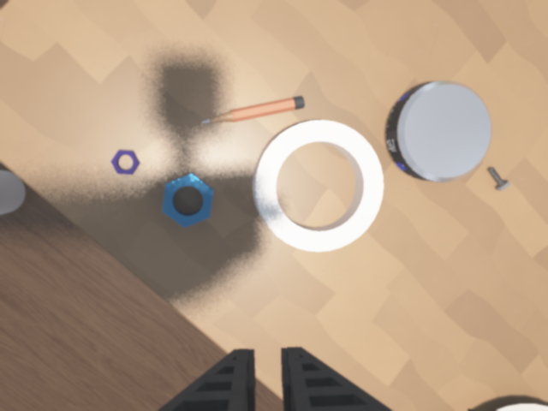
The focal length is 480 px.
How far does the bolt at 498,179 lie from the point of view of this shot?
Approximately 44.1 centimetres.
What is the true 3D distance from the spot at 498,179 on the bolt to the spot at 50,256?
Approximately 92.5 centimetres.
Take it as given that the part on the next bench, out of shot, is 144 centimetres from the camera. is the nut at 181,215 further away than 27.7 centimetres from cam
Yes.
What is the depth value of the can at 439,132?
Approximately 39.9 centimetres.
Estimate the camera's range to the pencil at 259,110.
Approximately 40 centimetres.
